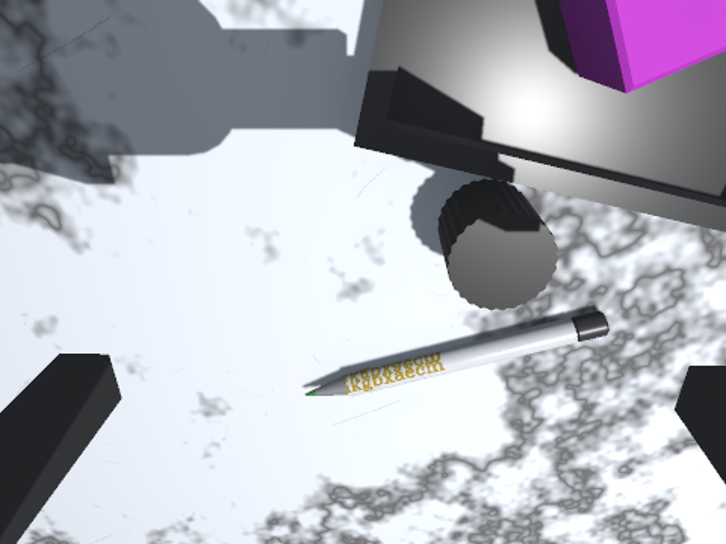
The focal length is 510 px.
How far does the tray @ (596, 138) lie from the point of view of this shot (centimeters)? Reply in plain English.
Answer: The tray @ (596, 138) sits about 15.7 centimetres away.
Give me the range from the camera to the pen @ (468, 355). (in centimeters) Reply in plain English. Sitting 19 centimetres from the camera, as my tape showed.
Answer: Depth: 19 centimetres.
